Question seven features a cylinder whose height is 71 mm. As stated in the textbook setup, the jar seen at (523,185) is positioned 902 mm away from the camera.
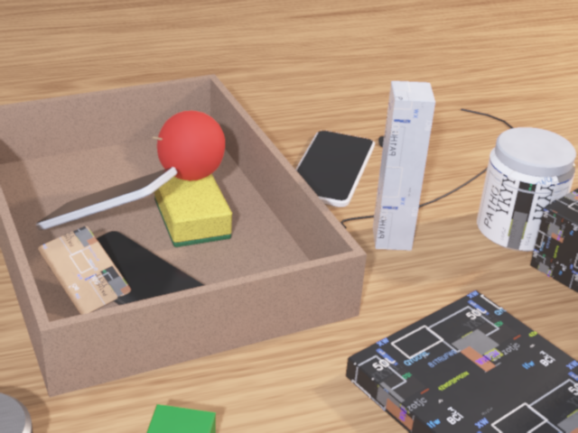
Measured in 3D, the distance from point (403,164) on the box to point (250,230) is 176 mm.
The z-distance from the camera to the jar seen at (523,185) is 902 mm.
